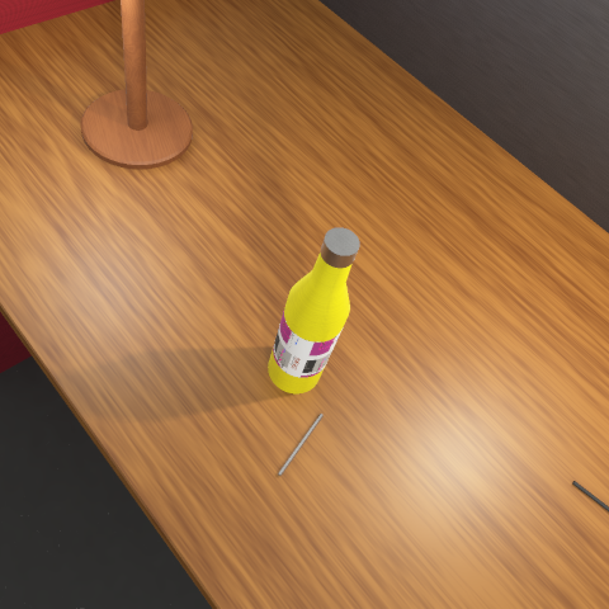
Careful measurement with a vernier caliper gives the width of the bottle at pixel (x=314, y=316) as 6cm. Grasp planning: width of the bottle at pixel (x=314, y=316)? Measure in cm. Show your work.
True size ~ 6.0 cm, as given
So the width is 6.0 cm.
